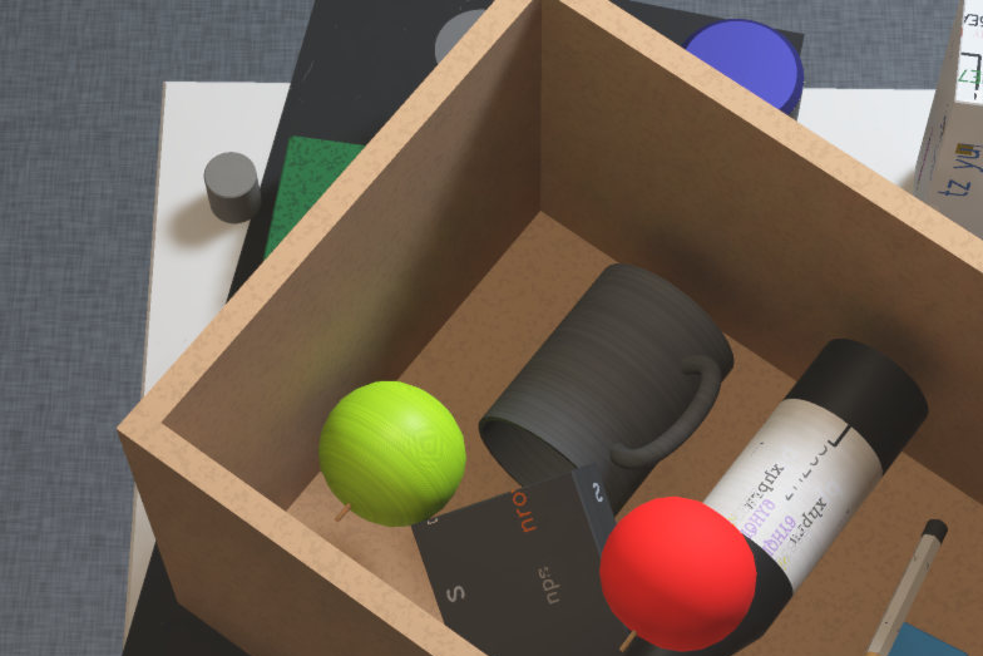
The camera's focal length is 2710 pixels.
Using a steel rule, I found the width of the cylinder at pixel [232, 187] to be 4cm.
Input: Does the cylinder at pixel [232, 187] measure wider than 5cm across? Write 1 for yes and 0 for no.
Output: 0
